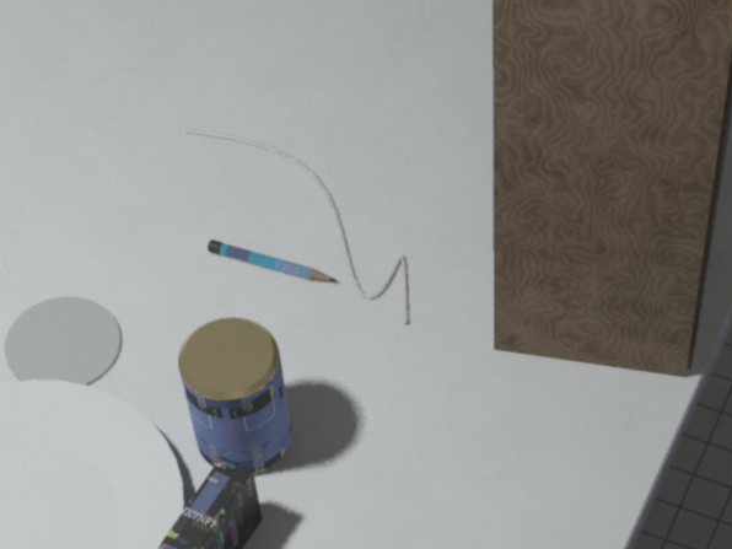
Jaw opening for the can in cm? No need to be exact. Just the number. 7
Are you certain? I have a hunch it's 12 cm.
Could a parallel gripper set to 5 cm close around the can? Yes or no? no
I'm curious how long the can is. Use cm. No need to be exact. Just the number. 12
